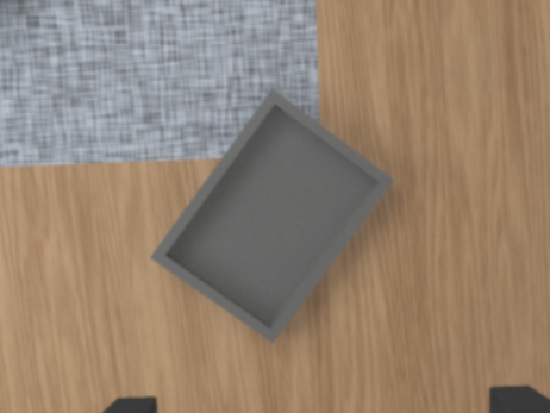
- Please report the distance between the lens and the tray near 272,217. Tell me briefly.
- Close to 0.316 meters.
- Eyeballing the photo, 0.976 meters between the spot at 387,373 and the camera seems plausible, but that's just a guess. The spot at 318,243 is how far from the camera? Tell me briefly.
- Depth: 0.319 meters.
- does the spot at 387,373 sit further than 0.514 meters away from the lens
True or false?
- false
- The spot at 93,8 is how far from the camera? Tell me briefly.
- Roughly 0.303 meters.
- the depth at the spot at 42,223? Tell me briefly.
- 0.312 meters.
